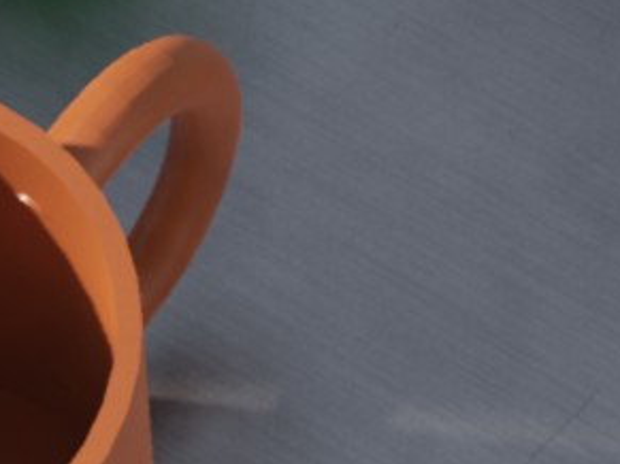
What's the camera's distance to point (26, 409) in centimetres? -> 50.5 cm
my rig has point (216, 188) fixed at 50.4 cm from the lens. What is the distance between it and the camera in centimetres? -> 50.4 cm
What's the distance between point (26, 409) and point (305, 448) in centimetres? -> 4.6 cm
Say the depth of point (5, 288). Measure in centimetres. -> 49 cm
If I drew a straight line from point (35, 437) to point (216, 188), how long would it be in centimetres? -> 5.9 cm
